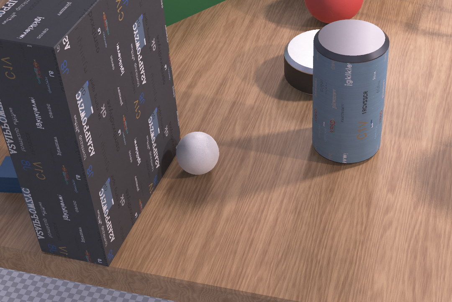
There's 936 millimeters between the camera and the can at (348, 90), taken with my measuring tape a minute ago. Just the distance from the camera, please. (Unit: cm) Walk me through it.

Depth = 93.6 cm (given)
So the depth is 93.6 cm.
